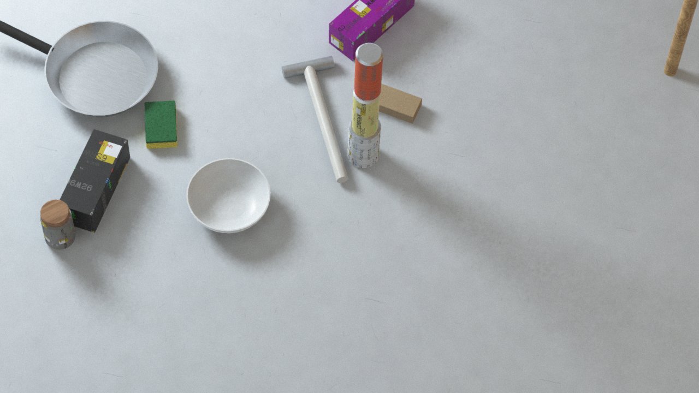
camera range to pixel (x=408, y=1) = 14.1 ft
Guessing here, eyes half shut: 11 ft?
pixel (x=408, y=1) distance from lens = 14.1 ft
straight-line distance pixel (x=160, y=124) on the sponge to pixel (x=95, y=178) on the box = 0.7 ft
